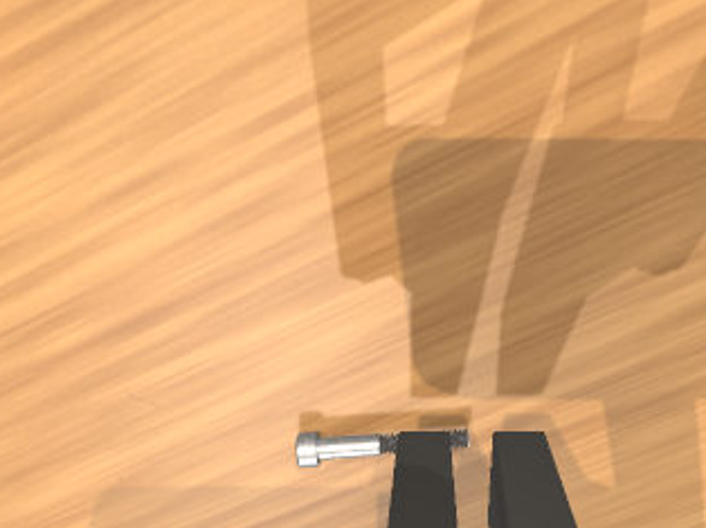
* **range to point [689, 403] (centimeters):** 15.6
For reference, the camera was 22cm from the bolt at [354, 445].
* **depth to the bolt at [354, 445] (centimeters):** 22
